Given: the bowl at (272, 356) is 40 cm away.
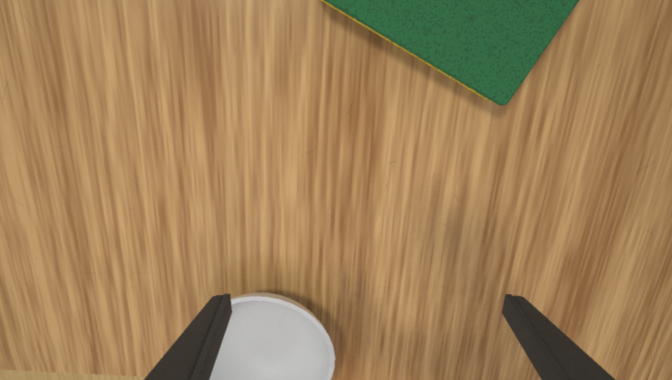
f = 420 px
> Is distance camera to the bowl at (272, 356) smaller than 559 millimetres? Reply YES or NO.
YES
